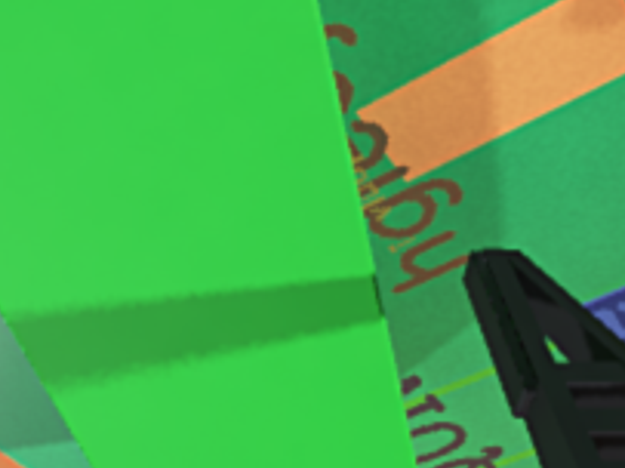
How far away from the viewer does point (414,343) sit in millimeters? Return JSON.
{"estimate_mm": 131}
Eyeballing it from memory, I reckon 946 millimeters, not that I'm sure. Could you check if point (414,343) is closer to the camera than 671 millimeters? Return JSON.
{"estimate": true}
